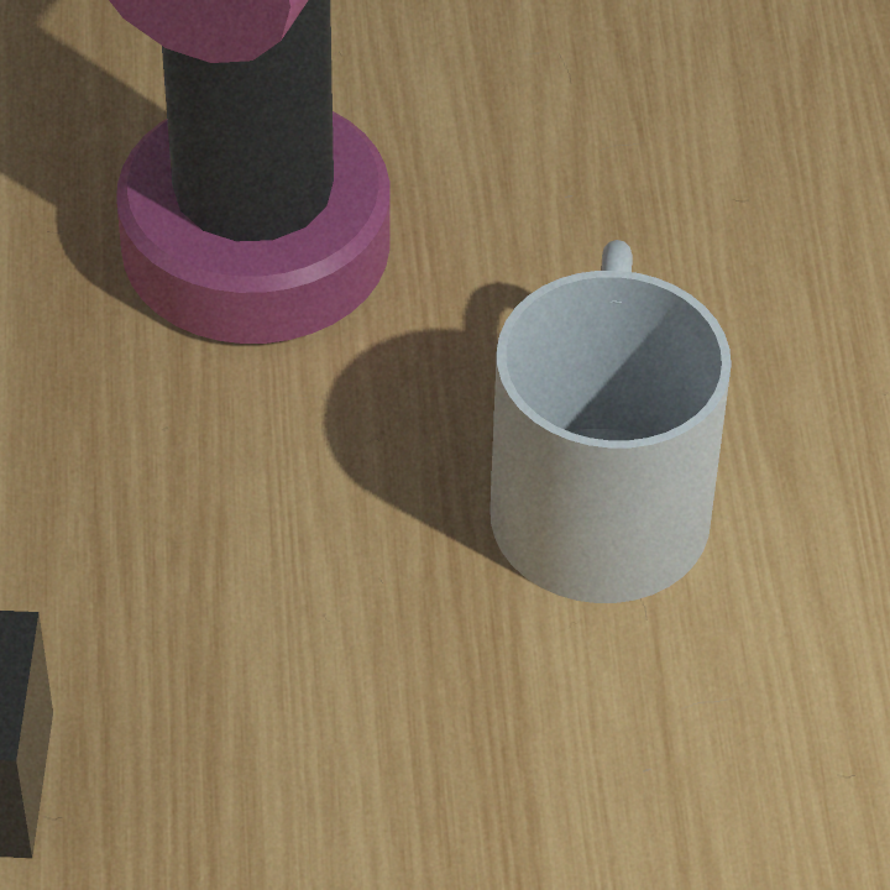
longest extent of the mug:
11.9 cm
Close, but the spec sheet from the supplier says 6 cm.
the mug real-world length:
6 cm
